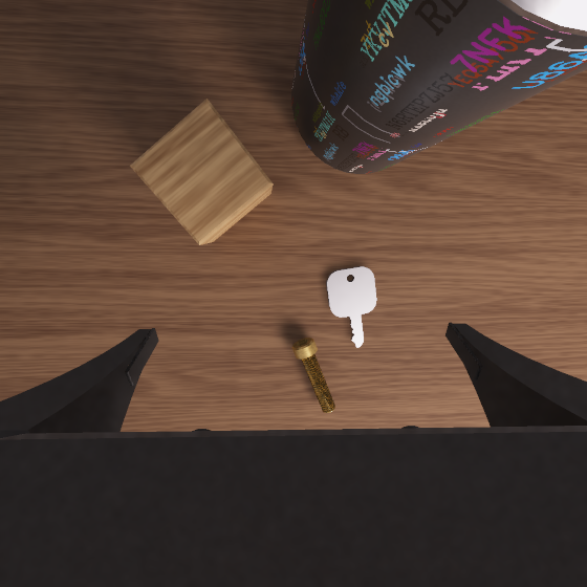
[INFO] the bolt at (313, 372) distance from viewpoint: 16.7 cm
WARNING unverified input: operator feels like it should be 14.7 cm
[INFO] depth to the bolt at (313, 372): 16.7 cm
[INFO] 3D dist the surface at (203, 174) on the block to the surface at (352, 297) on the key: 9.3 cm
